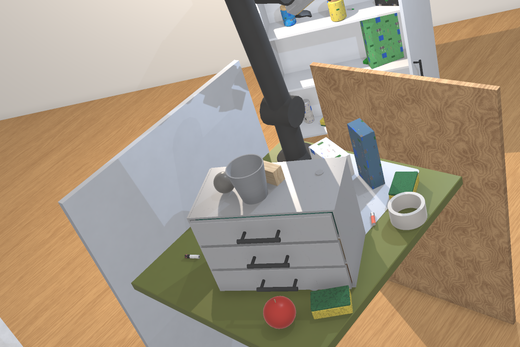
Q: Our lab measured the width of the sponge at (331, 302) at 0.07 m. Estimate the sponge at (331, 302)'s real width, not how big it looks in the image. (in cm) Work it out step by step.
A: Real size = 7.0 cm (your figure)
So the width is 7.0 cm.
